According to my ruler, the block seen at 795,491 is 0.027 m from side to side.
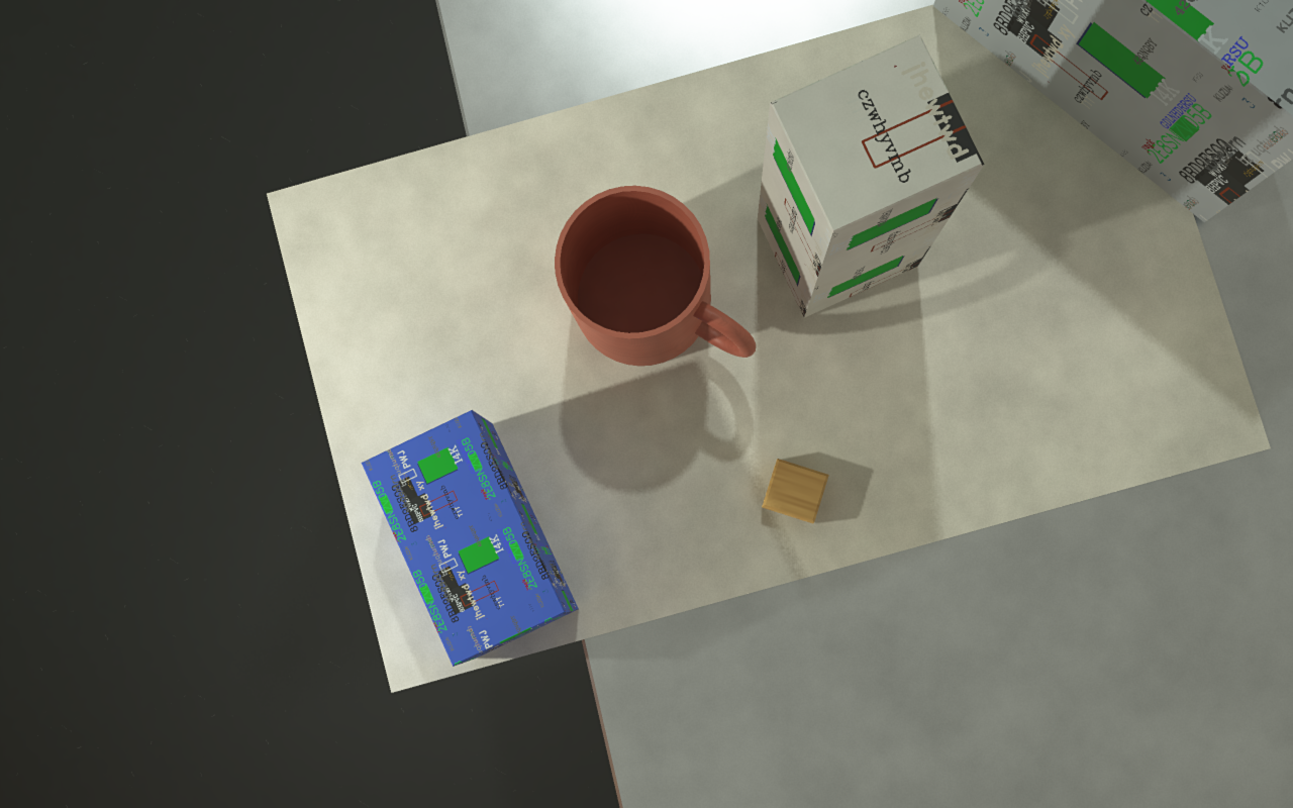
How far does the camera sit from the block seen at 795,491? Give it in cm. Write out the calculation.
Physical size = 2.7 cm, as given
Edge pixels: (769, 482), (820, 499)
Size in pixels = sqrt((820 - 769)**2 + (499 - 482)**2) = 54 px
Focal length ~ 1480 px
Depth = focal length * physical size / size in pixels = 1480 * 2.7 / 54 = 74.0 cm
